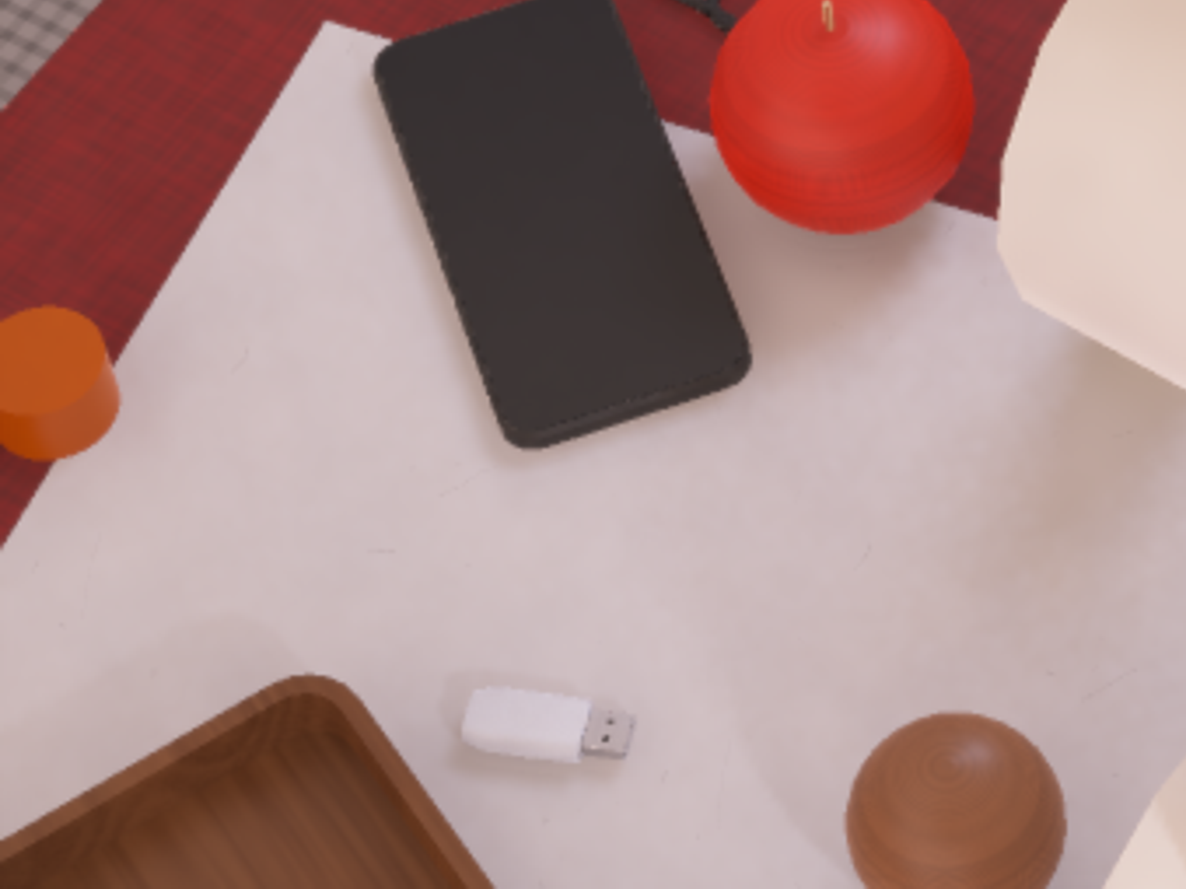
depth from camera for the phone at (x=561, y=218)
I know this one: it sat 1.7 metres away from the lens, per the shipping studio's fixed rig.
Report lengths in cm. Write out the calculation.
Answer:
Distance ≈ 170.0 cm (given)
There's nothing to calculate: the depth is 170.0 cm.
